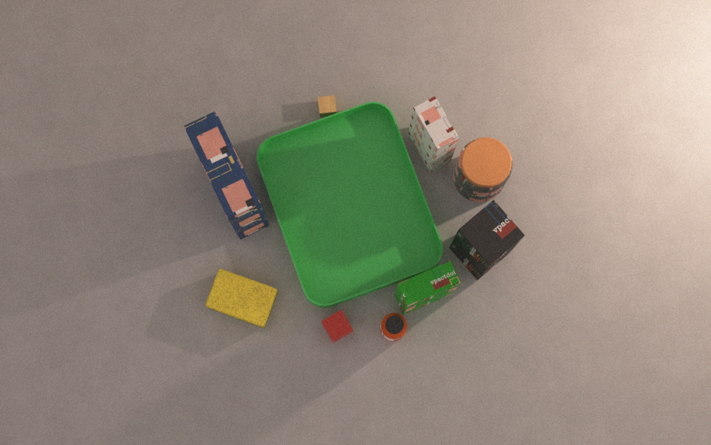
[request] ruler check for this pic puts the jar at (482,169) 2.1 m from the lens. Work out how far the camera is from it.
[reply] 2.1 m
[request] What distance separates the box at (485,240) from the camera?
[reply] approximately 2 m
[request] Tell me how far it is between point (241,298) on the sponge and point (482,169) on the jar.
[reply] approximately 0.5 m
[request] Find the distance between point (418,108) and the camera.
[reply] approximately 2.1 m
